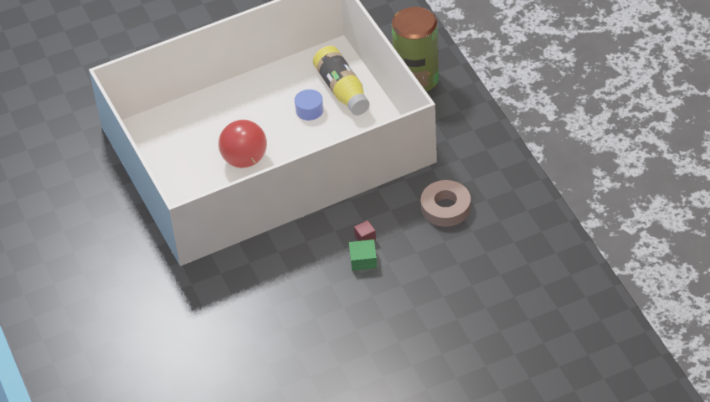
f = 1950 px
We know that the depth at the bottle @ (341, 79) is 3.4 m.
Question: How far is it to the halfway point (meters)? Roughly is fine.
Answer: It works out to 1.7 m.

